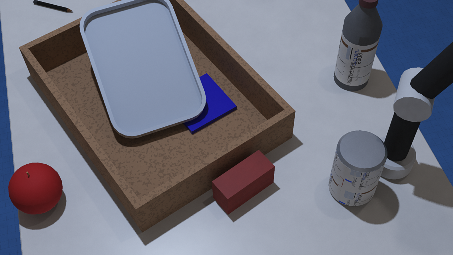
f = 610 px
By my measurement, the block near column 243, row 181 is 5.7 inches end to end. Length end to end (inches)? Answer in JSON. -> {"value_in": 5.7}
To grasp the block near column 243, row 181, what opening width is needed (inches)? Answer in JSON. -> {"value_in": 3.3}
